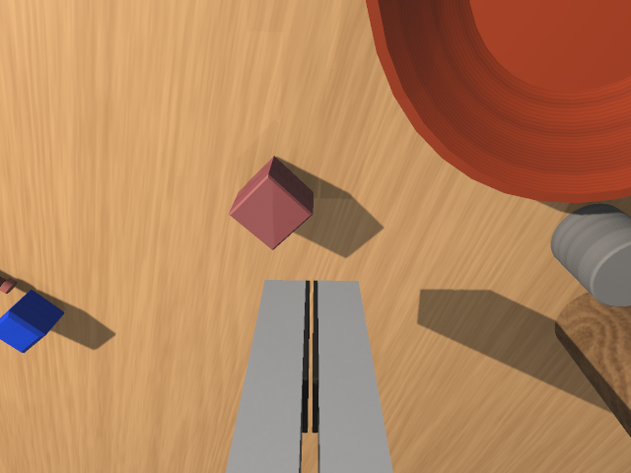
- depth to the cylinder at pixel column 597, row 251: 13.4cm
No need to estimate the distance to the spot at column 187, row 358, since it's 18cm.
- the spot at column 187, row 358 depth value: 18cm
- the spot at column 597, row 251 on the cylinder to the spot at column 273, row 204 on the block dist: 10.3cm
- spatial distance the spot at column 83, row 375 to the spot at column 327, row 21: 18.6cm
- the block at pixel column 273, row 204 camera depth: 12.1cm
